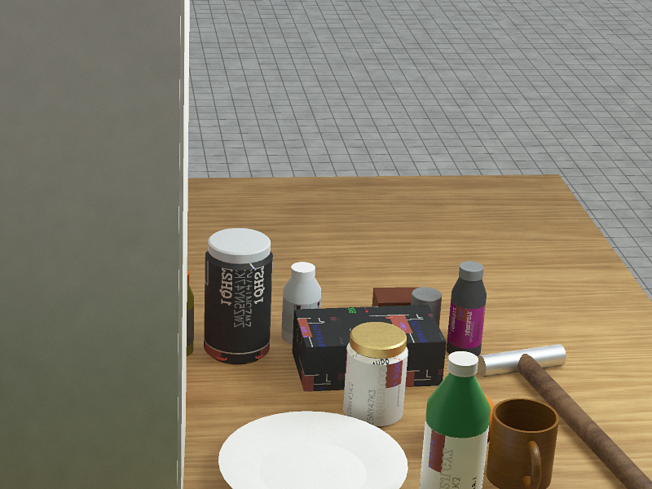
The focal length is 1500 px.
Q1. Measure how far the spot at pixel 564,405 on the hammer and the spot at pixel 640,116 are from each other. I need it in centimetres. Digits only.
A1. 303

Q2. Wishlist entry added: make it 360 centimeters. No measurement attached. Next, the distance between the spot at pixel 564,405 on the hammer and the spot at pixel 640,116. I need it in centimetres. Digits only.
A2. 303

